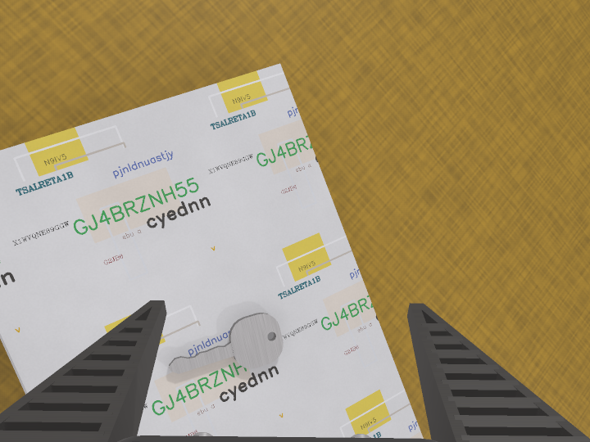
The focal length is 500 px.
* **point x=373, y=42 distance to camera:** 27.3 cm
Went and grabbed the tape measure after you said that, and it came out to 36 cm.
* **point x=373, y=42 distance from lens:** 36 cm
